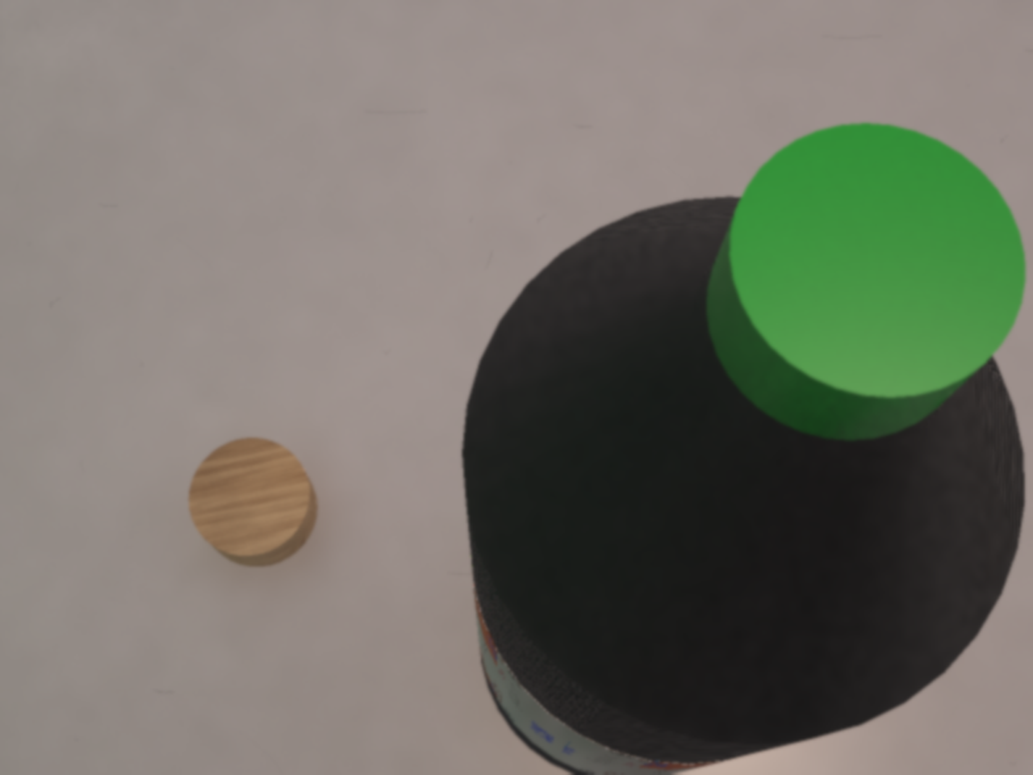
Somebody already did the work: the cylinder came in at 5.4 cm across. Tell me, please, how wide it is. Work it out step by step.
Real size = 5.4 cm (your figure)
There's nothing to calculate: the width is 5.4 cm.
